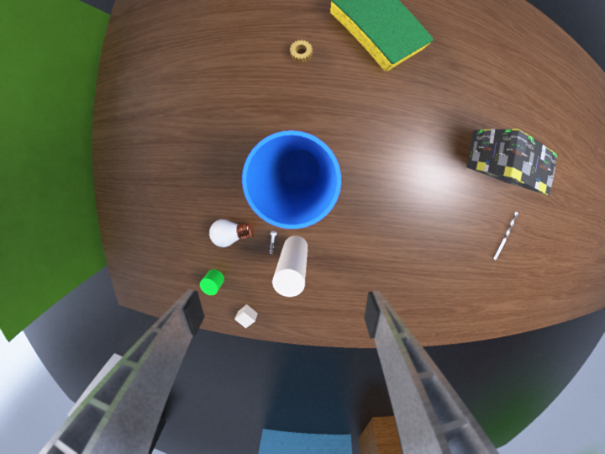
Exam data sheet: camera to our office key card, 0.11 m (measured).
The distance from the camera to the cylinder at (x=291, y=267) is 0.218 m.
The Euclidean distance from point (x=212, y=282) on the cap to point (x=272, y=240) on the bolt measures 0.097 m.
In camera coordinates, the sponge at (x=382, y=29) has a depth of 0.184 m.
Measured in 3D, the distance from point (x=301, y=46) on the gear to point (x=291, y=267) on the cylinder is 0.238 m.
